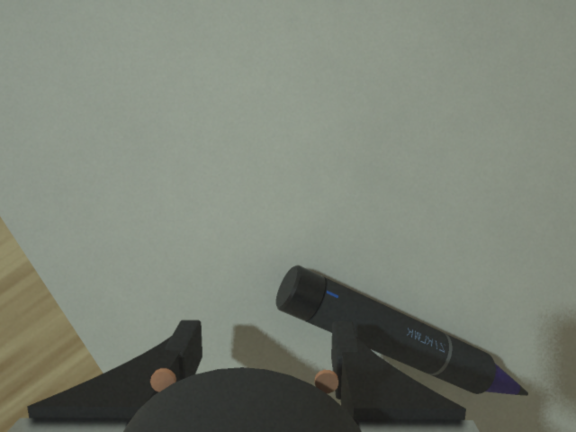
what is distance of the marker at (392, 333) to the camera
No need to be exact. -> Around 0.17 metres.
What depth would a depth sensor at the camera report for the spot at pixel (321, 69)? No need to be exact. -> Around 0.17 metres.
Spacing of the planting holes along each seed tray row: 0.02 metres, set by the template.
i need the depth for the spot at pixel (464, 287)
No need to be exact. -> Around 0.19 metres.
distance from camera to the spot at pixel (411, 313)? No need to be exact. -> Around 0.19 metres.
